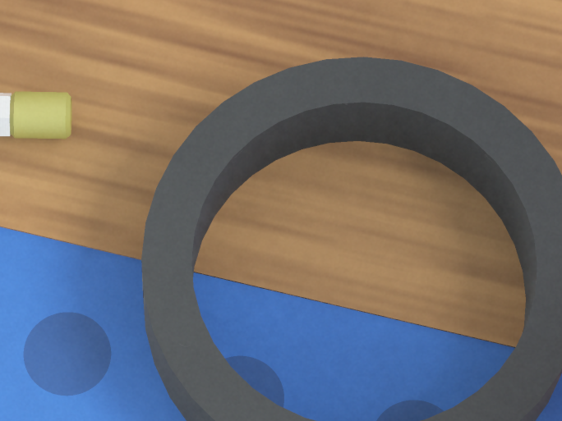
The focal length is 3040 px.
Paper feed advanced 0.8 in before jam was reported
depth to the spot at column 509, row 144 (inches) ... 26.8
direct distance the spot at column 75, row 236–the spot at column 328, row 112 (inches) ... 2.5
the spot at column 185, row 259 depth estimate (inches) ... 26.3
